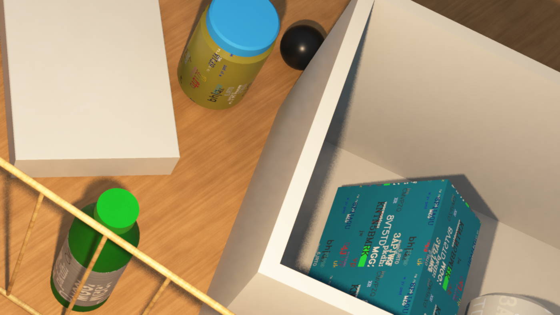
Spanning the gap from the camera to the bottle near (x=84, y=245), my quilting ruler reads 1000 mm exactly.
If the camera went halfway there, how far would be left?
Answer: 500 mm.
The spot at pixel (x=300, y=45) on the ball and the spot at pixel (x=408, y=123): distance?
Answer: 153 mm.
